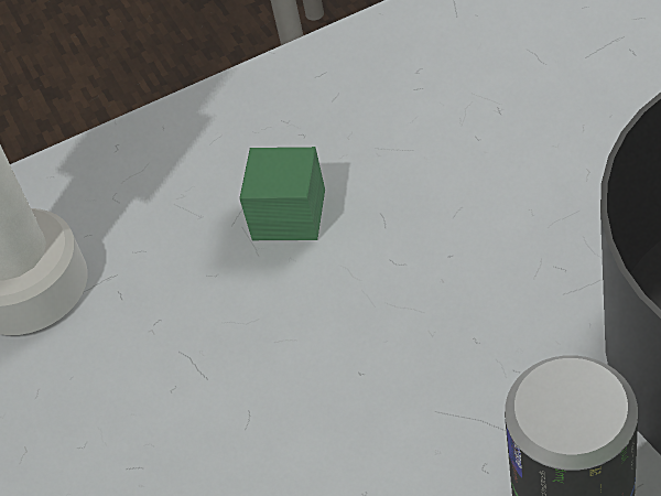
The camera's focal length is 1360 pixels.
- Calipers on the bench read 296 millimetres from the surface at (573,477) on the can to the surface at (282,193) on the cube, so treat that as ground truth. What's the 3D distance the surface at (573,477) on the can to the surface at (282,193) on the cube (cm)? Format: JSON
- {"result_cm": 29.6}
